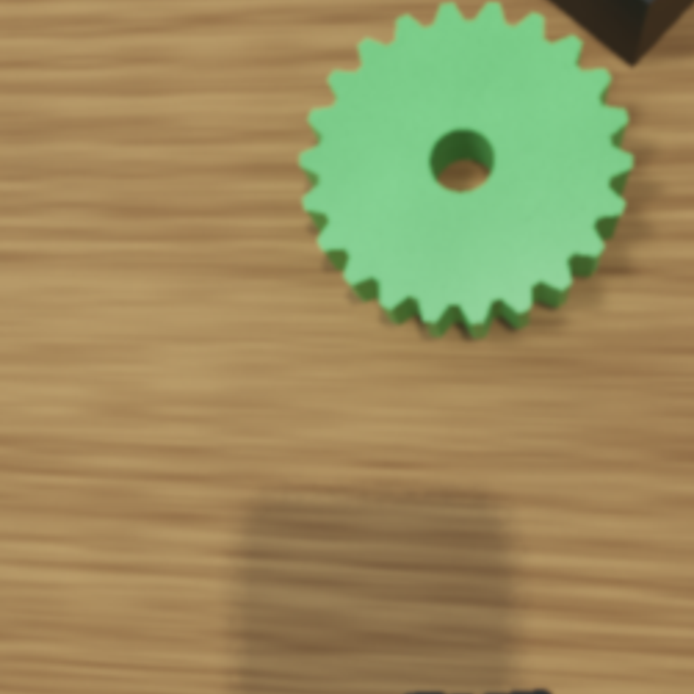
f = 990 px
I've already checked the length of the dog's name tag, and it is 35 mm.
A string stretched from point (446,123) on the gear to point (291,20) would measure 45 mm.
